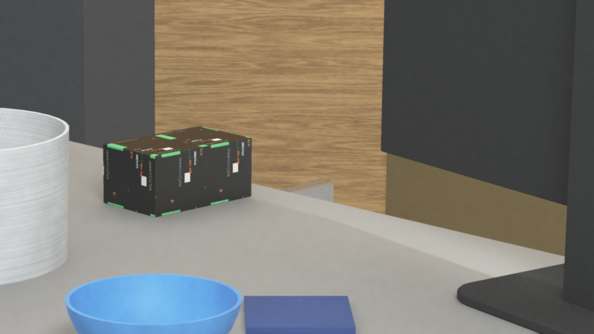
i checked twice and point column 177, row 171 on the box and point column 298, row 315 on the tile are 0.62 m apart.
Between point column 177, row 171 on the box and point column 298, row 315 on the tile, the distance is 0.62 m.
